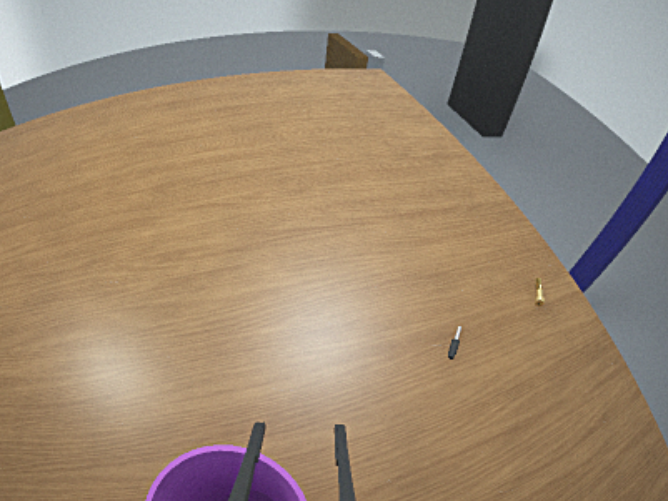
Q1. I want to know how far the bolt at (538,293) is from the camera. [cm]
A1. 39.1 cm

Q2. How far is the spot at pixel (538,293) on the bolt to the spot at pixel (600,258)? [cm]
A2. 111 cm

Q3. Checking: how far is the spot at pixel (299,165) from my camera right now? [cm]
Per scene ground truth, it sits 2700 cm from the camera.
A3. That 2700 cm doesn't fit this picture. I'd estimate 51.3 cm.

